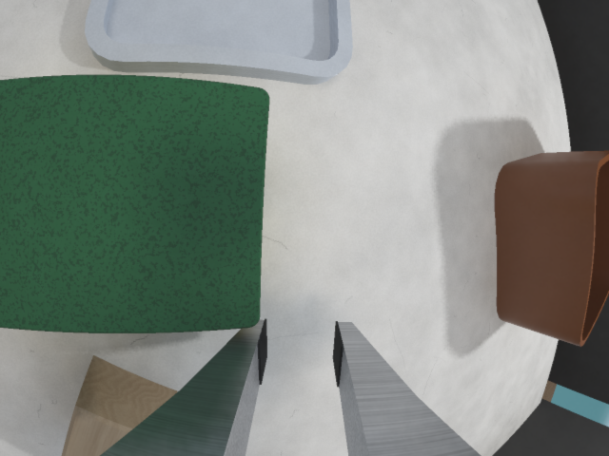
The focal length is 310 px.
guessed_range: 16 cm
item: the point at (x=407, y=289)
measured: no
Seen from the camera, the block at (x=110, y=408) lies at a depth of 7.8 cm.
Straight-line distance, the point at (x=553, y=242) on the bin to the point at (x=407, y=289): 11.3 cm.
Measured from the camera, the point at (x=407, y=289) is 16.8 cm away.
